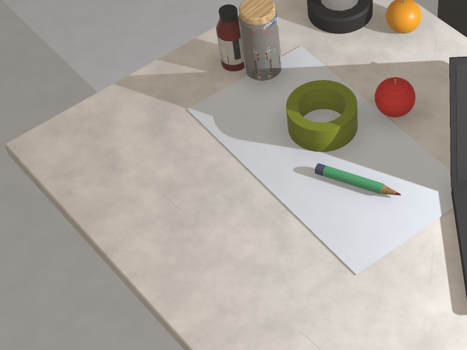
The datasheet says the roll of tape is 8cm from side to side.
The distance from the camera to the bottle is 132cm.
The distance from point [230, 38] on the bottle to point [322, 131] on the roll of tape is 18cm.
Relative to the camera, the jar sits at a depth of 129cm.
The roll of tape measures 8cm across.
